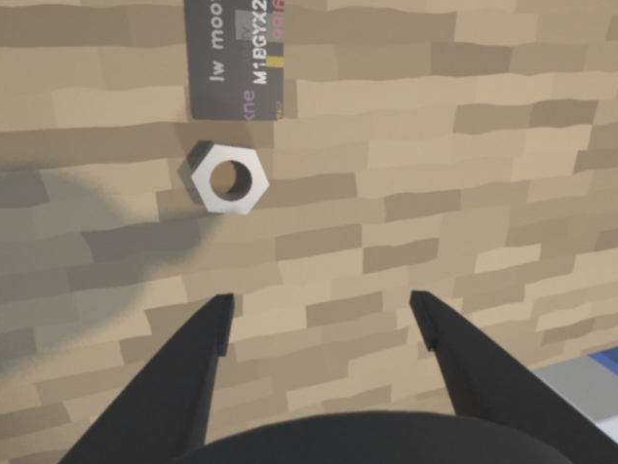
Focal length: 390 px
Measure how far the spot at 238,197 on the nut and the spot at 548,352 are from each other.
They're about 35.9cm apart.

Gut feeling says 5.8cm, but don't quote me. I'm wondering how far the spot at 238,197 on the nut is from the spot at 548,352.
Around 35.9cm.

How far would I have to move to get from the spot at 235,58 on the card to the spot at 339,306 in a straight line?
It comes to 18.7cm.

